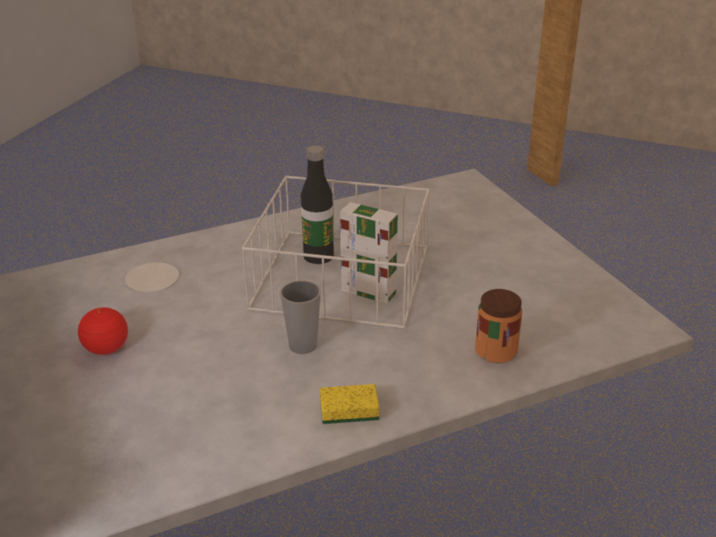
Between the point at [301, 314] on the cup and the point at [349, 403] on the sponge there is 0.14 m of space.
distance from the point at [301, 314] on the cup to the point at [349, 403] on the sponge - 0.14 m
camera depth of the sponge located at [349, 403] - 1.07 m
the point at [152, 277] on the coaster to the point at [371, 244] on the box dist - 0.34 m
